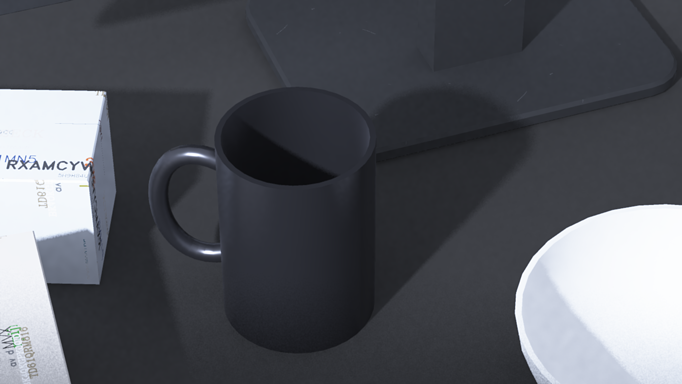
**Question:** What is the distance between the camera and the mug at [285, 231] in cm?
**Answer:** Approximately 98.7 cm.

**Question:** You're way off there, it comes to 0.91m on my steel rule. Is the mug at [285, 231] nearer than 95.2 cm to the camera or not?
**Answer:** yes

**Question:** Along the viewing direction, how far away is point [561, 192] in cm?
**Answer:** The camera is 104.3 cm from point [561, 192].

